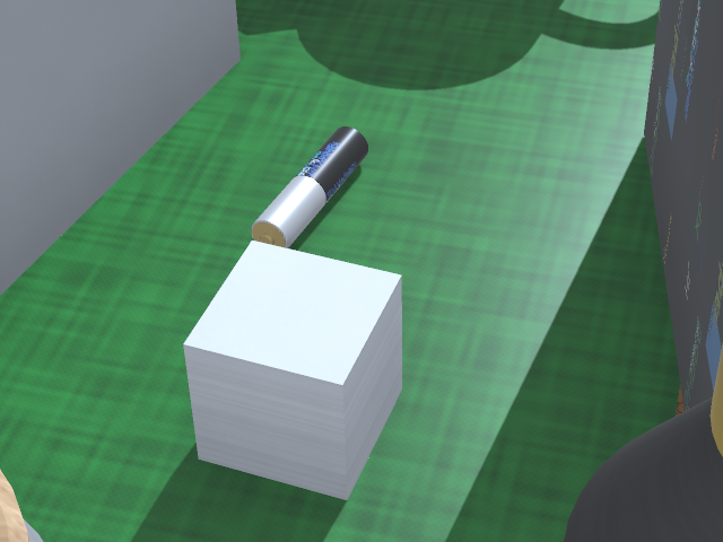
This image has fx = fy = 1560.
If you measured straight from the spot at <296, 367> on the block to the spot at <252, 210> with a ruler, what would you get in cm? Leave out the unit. 10
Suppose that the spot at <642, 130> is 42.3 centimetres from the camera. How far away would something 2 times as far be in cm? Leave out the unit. 84.6
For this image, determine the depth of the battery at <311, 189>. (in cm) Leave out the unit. 39.1
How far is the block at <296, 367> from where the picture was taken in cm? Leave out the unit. 30.8
